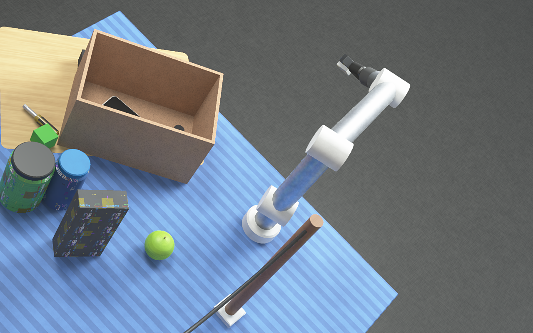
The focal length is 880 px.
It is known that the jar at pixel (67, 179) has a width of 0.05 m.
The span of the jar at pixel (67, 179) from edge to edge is 0.05 m.
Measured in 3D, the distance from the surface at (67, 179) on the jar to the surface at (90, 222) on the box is 0.09 m.
